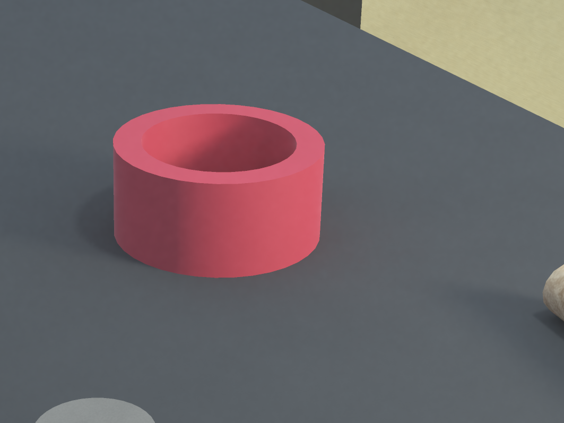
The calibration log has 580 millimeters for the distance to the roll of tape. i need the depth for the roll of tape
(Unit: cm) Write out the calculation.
Distance from the camera ~ 58.0 cm (as stated)
There's nothing to calculate: the depth is 58.0 cm.
